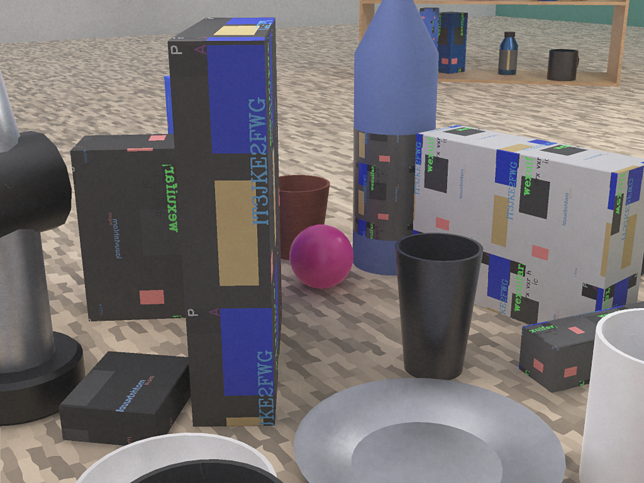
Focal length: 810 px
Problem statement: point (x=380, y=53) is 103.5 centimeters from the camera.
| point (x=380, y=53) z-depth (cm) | 103.5 |
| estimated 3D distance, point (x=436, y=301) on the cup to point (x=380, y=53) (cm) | 38 |
